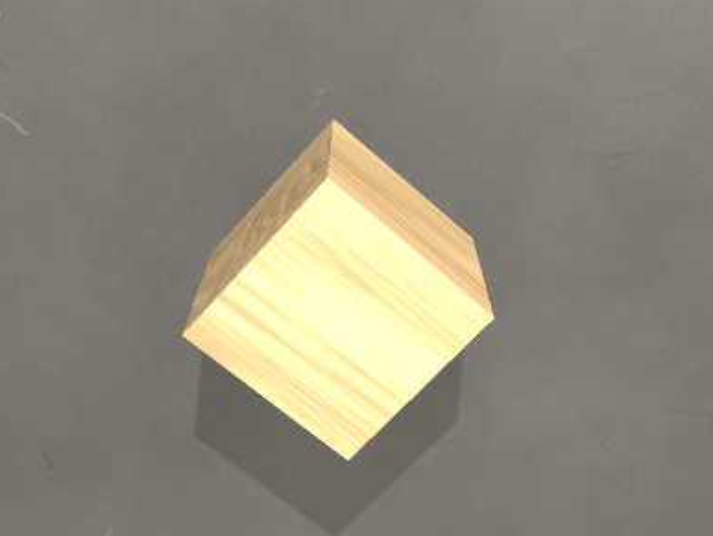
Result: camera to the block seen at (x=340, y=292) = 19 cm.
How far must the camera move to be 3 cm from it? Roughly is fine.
It works out to 16 cm.
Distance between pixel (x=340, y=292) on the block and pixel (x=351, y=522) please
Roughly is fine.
From pixel (x=340, y=292) on the block to pixel (x=351, y=522) it is 9 cm.
